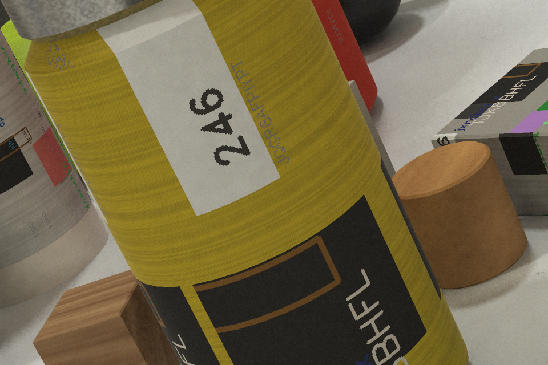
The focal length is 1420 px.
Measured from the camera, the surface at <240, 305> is 11.9 inches away.
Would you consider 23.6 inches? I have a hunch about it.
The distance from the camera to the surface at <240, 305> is 11.9 inches.
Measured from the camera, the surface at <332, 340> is 12.1 inches away.
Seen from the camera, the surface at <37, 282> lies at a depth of 20.4 inches.
